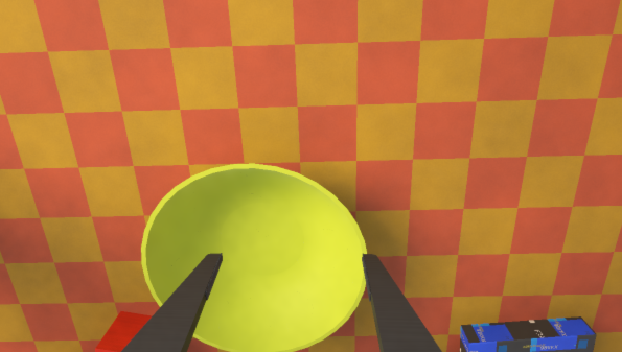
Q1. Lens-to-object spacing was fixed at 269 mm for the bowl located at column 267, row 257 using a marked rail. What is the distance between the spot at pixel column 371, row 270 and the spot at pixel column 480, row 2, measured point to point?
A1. ~159 mm

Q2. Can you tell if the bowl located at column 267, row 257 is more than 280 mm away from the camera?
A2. no

